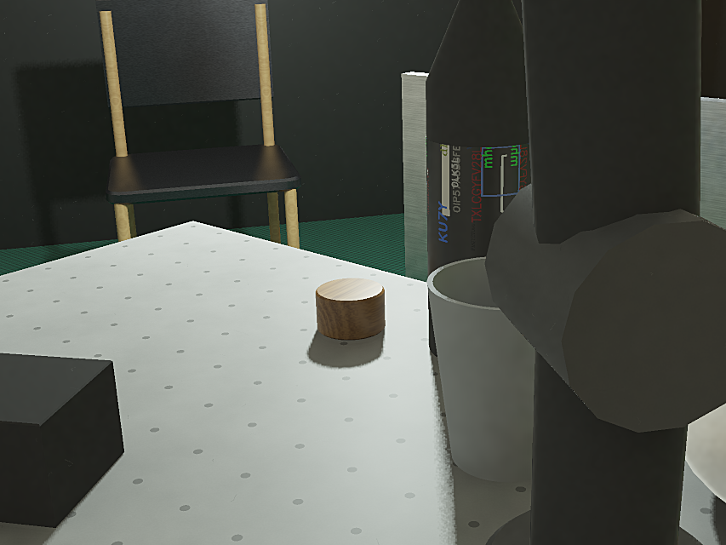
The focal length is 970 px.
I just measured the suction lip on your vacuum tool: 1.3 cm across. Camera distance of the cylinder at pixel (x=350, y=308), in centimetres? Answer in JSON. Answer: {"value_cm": 69.5}
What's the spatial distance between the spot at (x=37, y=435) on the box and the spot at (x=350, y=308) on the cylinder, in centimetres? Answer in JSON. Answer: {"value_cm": 27.2}
